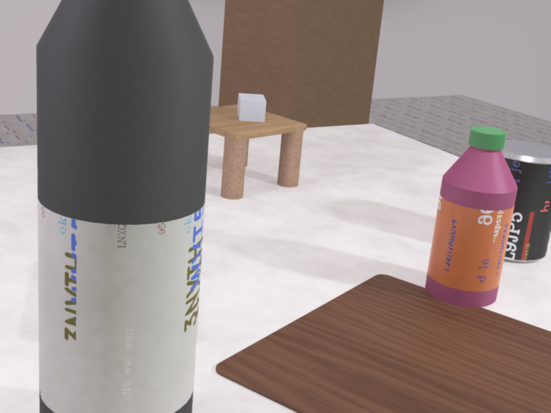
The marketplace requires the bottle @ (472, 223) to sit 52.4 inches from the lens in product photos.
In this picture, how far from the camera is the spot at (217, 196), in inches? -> 37 inches
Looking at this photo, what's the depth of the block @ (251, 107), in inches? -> 37.9 inches
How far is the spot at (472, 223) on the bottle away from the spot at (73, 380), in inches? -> 14.9 inches
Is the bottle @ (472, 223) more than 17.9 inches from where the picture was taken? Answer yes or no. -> yes
